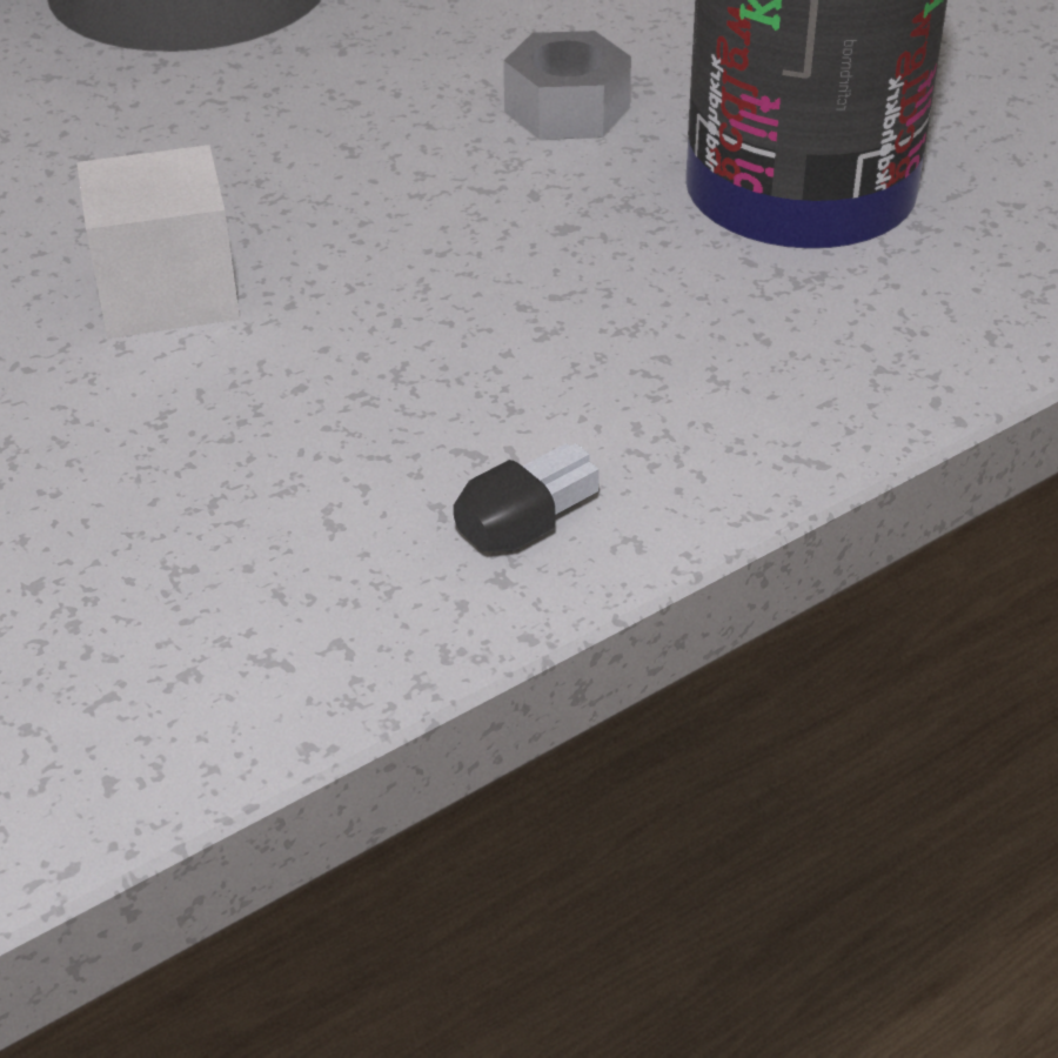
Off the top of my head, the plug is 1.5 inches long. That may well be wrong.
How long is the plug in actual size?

around 1.3 inches

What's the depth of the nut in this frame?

around 21.2 inches

